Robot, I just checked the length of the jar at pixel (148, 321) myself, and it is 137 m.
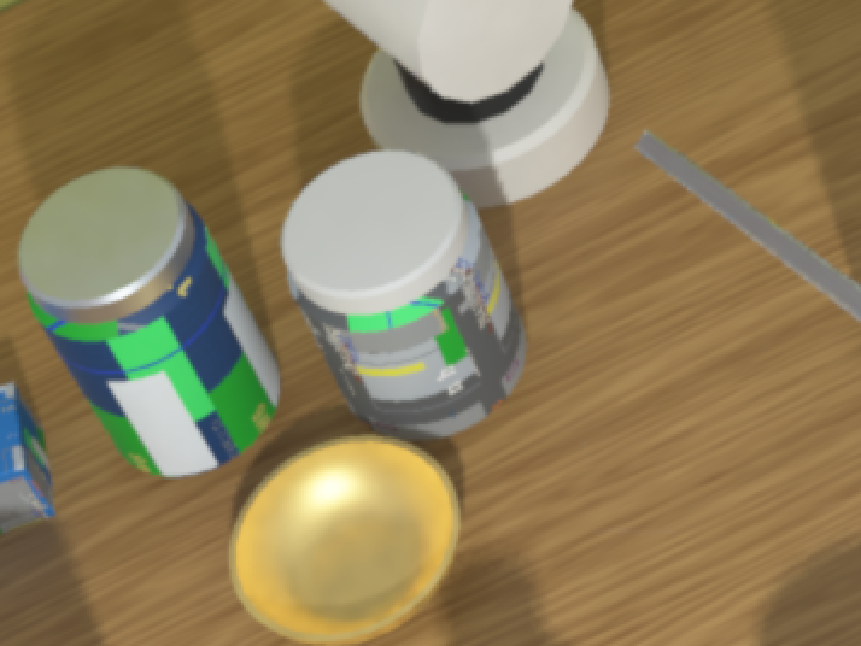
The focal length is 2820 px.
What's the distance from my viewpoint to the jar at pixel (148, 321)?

About 1123 mm.

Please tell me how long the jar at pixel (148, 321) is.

Roughly 137 mm. The 137 m figure must have the wrong number or unit.

